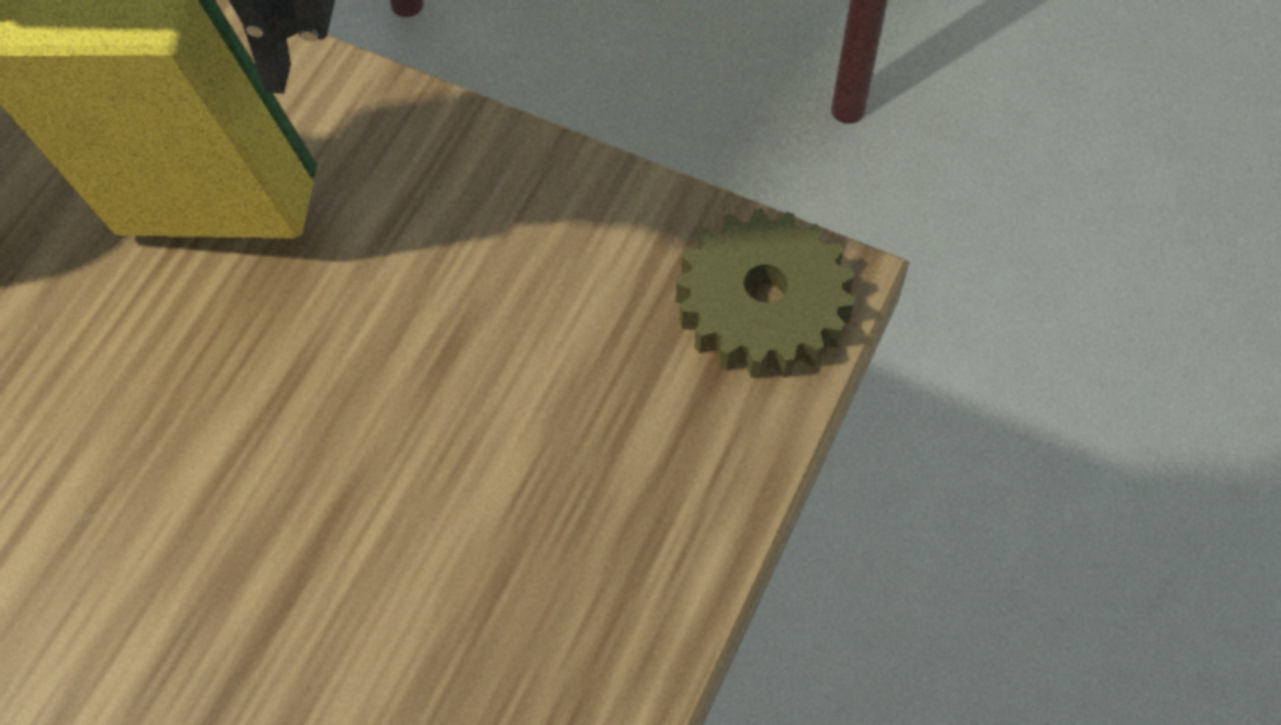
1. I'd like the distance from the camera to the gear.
552 millimeters
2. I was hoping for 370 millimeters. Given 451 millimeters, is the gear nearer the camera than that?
no
